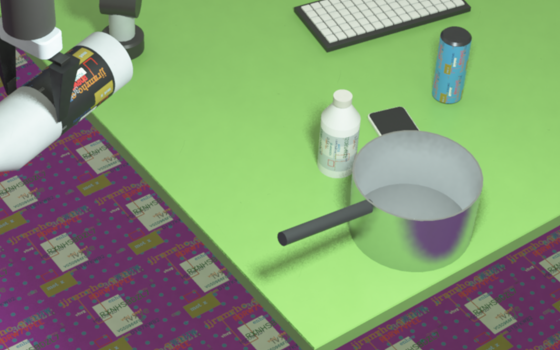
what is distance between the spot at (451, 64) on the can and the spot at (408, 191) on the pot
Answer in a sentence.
I get 0.25 meters.
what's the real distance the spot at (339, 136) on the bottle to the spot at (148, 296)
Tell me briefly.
Estimated: 1.14 meters.
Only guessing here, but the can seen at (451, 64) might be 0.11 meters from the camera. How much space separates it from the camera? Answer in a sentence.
It's about 2.5 meters away.
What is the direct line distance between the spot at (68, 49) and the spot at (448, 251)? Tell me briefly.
Just about 0.8 meters.
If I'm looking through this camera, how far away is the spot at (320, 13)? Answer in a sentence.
It's about 2.7 meters away.
